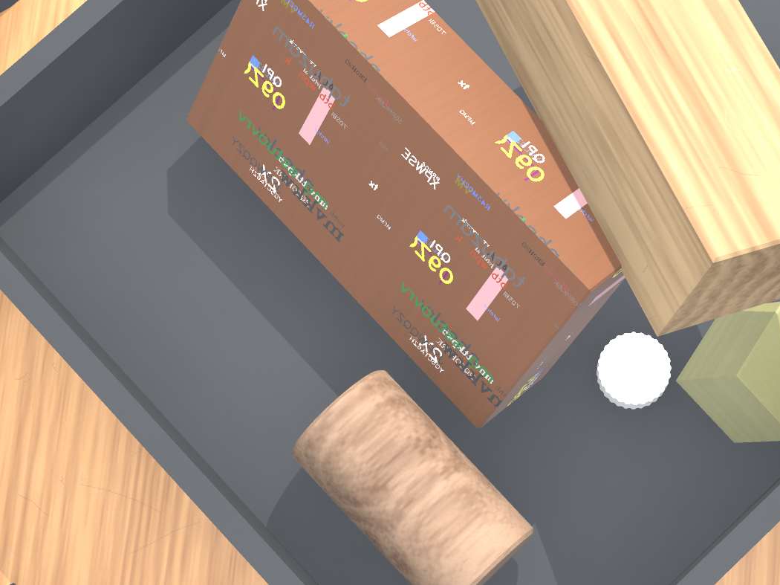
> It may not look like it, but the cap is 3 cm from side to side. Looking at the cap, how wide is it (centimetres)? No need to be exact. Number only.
3
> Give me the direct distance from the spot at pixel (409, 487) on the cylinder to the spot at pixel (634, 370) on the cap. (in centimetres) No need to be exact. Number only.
11
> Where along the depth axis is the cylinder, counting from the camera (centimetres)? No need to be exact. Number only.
74
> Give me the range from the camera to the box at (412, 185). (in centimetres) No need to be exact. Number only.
73
